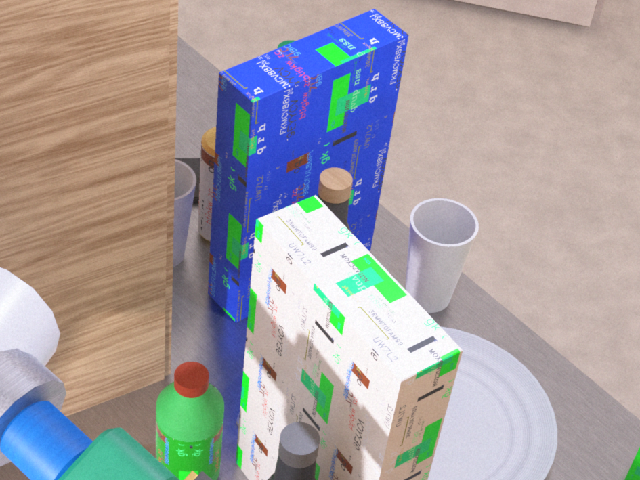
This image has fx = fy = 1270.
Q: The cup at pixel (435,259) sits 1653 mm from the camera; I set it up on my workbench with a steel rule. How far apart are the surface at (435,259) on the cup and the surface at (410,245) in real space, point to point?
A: 44 mm
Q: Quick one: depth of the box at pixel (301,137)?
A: 1530 mm
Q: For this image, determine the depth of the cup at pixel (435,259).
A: 1653 mm
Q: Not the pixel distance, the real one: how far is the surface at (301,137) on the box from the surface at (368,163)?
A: 164 mm
